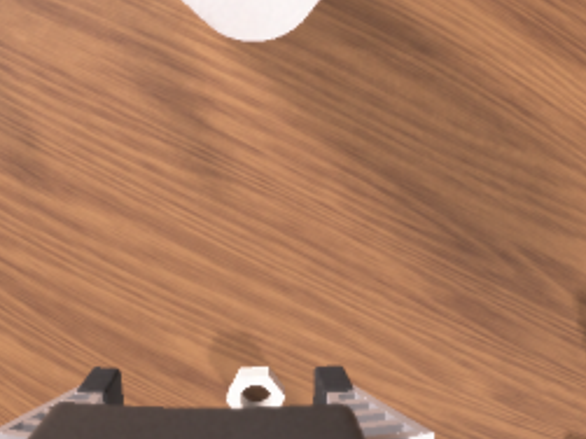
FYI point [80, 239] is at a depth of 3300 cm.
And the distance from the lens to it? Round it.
It looks closer to 19 cm, so I'd double-check that 3300 cm.
